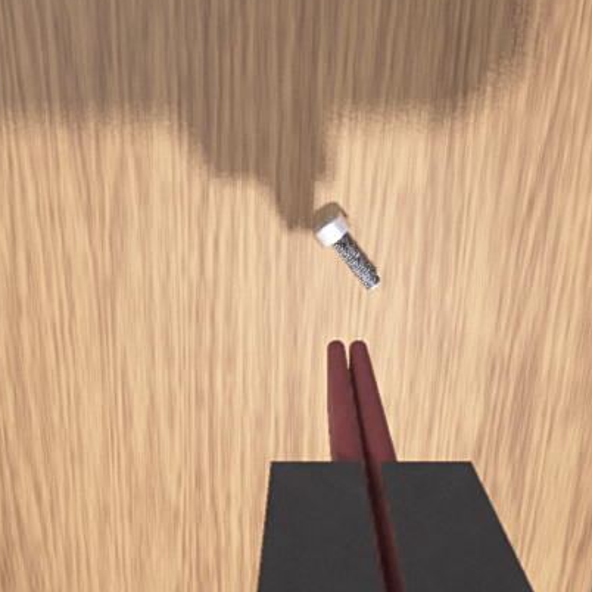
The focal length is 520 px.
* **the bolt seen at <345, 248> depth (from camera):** 209 millimetres.
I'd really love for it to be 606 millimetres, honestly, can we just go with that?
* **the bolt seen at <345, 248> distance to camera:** 209 millimetres.
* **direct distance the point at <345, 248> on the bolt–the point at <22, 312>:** 146 millimetres.
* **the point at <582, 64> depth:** 195 millimetres.
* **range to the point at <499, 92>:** 199 millimetres.
